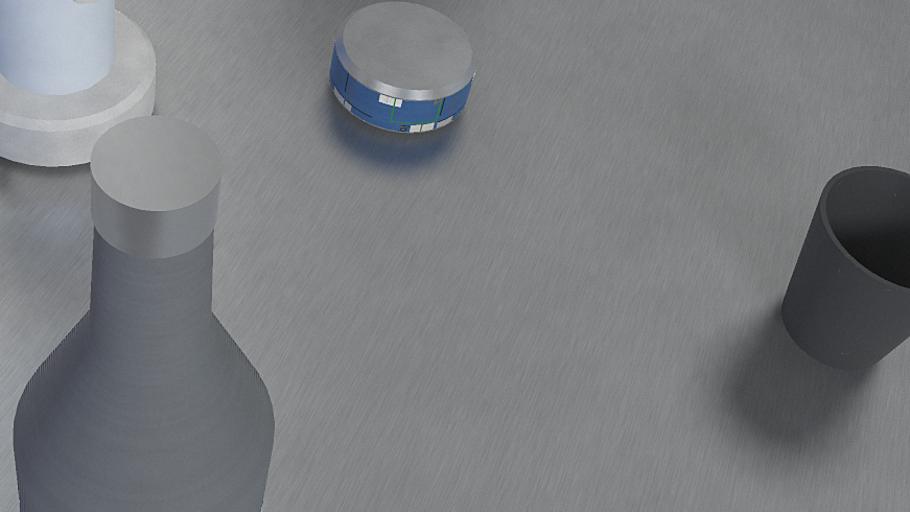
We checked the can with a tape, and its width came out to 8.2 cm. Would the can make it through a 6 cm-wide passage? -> no
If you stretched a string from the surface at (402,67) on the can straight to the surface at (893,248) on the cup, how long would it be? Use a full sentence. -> As the crow flies, the surface at (402,67) on the can to the surface at (893,248) on the cup is 28.9 cm.
